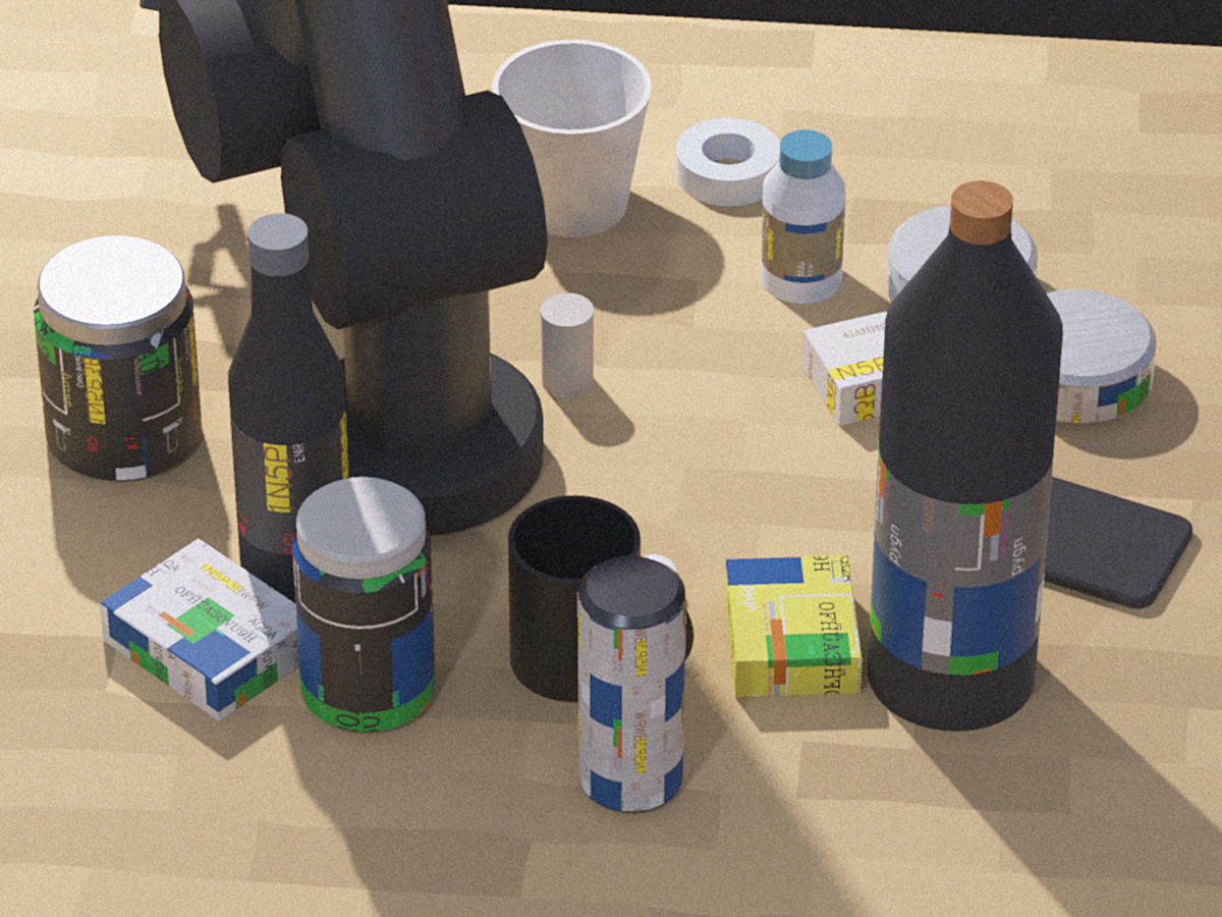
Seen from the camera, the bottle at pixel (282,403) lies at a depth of 2.42 m.
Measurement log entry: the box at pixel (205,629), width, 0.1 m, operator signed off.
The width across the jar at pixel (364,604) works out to 0.07 m.
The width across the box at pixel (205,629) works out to 0.1 m.
